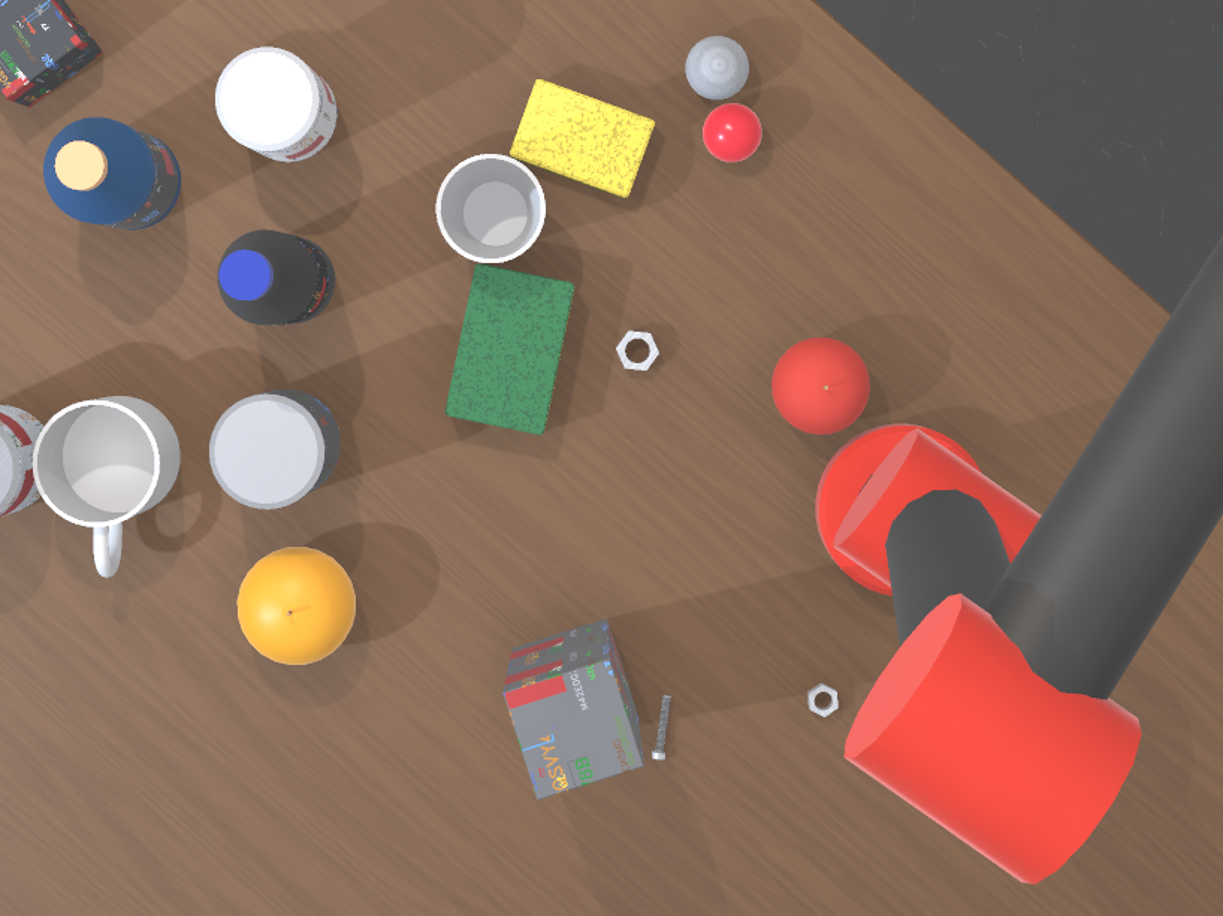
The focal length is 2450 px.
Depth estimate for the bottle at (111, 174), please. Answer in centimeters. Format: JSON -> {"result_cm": 152}
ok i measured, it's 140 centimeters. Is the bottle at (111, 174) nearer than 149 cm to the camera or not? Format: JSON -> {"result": true}
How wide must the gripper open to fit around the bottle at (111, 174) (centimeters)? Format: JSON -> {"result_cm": 6}
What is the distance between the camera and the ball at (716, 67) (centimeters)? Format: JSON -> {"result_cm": 150}
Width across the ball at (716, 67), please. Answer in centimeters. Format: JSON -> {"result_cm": 4}
